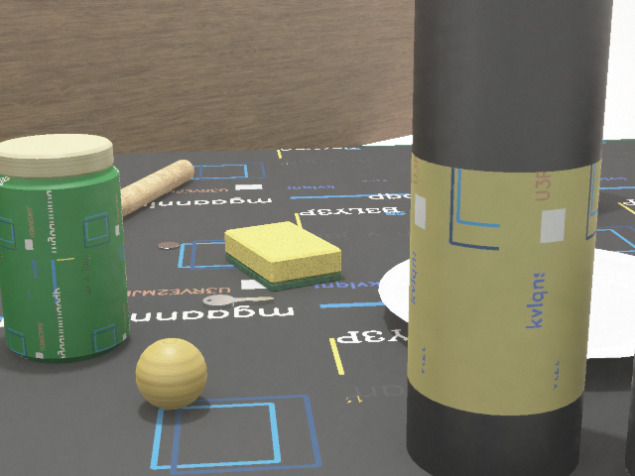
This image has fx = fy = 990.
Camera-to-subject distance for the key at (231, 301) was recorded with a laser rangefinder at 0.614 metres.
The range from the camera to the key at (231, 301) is 0.614 metres.
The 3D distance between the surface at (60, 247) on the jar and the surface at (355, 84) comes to 3.958 metres.
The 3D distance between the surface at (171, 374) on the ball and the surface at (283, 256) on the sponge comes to 0.194 metres.
